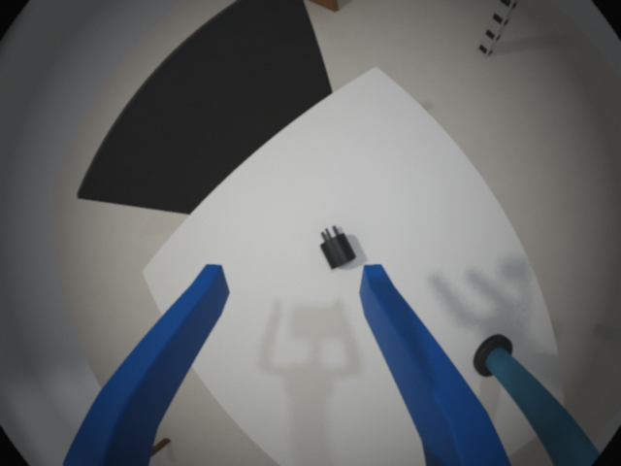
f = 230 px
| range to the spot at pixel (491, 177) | 36.8 in |
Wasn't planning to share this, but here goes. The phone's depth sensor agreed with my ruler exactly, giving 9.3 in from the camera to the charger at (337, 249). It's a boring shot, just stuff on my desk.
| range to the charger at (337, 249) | 9.3 in |
